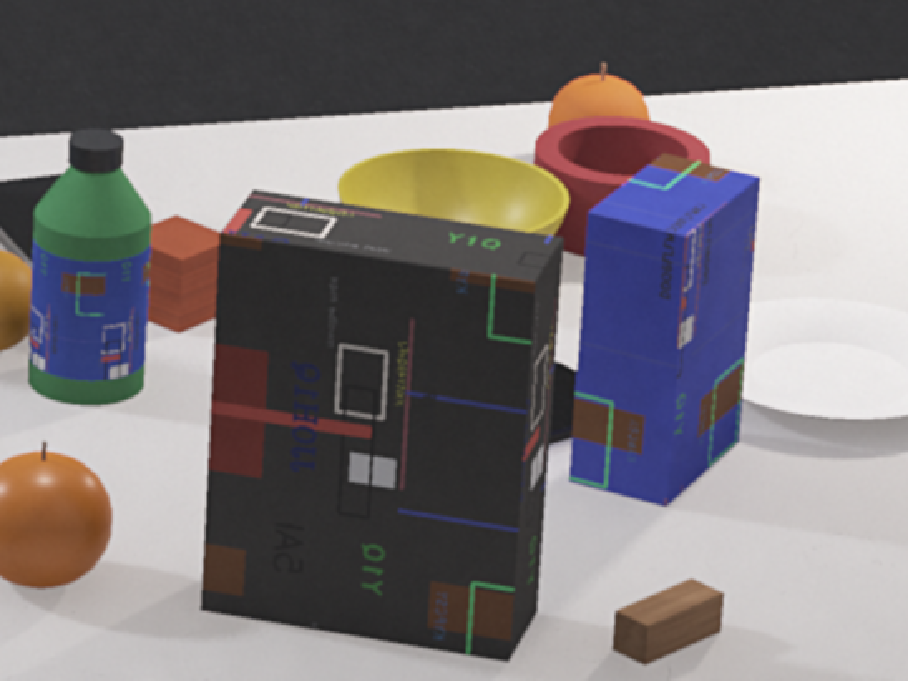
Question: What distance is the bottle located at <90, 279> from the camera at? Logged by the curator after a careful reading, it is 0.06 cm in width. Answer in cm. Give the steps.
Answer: 0.06 cm can't be right, so I'll go by the picture.
Physical size: about 6.2 cm
Endpoints: (32, 265), (148, 270)
Size in the image = sqrt((148 - 32)^2 + (270 - 265)^2) = 116 px
Focal length: about 6760 px
Depth = focal length * physical size / size in the image = 6760 * 6.2 / 116 = 361.3 cm
